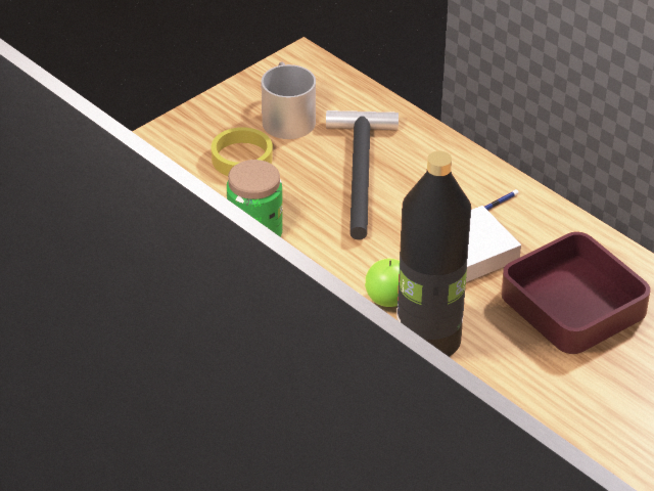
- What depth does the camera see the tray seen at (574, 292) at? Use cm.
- 257 cm
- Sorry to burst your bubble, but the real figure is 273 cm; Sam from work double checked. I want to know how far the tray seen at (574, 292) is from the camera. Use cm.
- 273 cm
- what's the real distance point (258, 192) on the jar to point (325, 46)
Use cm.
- 201 cm
